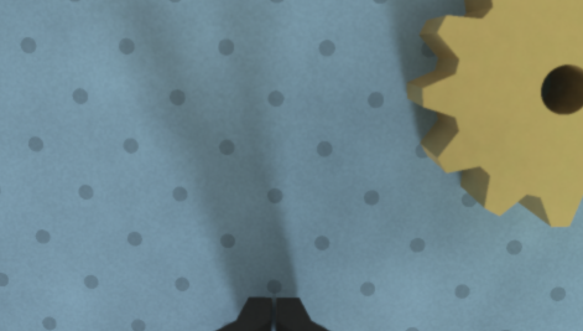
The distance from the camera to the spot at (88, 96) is 6 inches.
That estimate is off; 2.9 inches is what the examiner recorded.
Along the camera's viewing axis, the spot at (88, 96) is 2.9 inches out.
